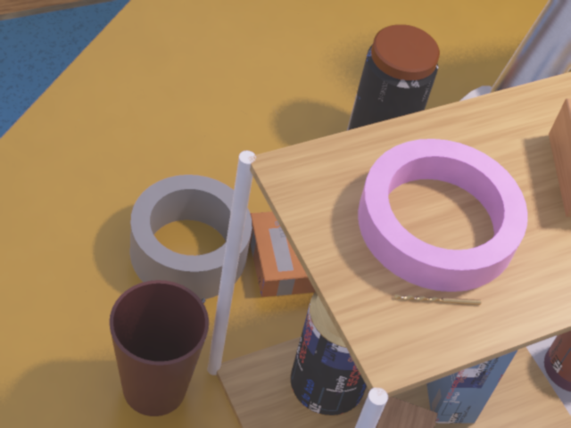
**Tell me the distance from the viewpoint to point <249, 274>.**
39.9 inches

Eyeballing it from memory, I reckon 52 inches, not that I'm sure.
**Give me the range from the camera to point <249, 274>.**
39.9 inches

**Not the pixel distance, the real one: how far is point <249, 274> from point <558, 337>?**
11.3 inches

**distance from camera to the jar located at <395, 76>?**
39.3 inches

